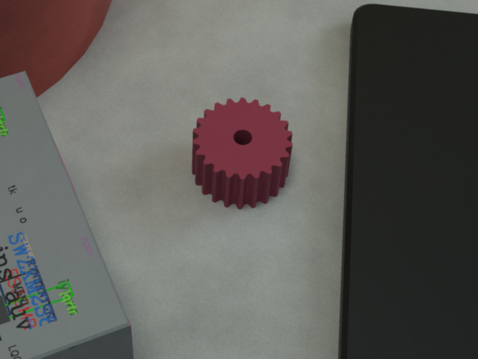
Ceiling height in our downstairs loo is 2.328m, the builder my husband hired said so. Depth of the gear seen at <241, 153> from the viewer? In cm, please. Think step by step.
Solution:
Physical size ~ 3.7 cm
Opposite edges: (192, 152), (290, 154)
Size in the image = sqrt((290 - 192)**2 + (154 - 152)**2) = 98 px
Focal length ~ 1060 px
Depth = focal length * physical size / size in the image = 1060 * 3.7 / 98 = 40.0 cm
